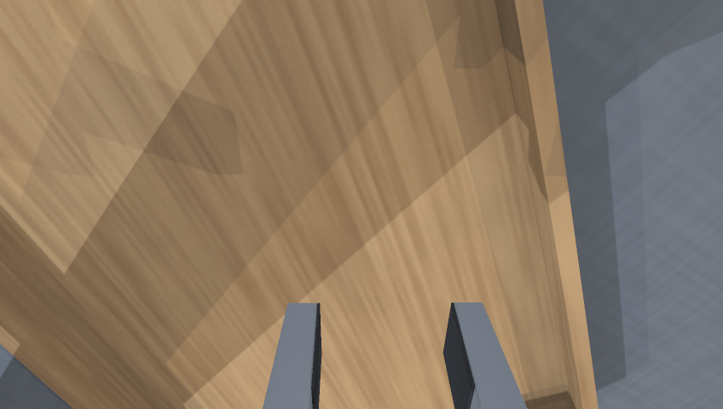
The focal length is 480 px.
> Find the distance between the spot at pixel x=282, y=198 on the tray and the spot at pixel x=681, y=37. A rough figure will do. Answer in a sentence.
It's about 13 cm.
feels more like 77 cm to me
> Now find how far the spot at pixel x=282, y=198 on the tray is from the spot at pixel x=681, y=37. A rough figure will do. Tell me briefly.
13 cm
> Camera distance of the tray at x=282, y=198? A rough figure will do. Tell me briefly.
Estimated at 16 cm.
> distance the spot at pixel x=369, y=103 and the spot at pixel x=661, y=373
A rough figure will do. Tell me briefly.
About 19 cm, straight-line.
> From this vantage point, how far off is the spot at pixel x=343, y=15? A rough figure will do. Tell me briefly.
Around 13 cm.
